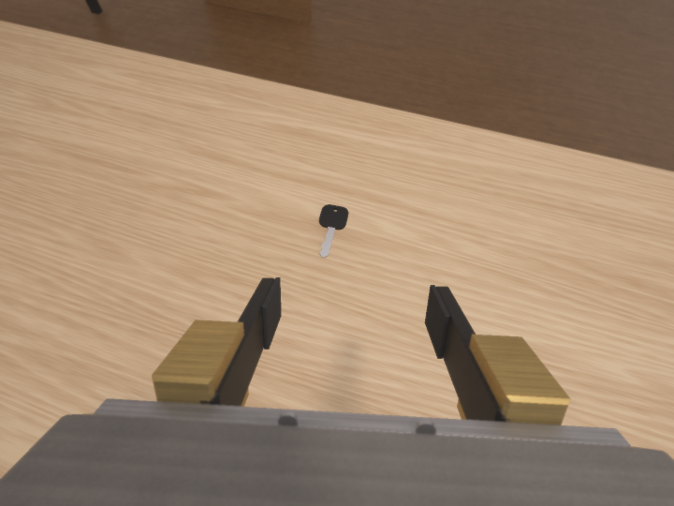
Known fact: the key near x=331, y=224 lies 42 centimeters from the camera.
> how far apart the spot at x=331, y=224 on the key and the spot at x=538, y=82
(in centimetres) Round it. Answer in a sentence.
I get 322 centimeters.
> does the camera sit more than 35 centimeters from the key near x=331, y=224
Yes
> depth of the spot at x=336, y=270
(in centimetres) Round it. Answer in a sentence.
The depth is 39 centimeters.
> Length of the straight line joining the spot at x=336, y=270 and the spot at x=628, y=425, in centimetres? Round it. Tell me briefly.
Straight line: 31 centimeters.
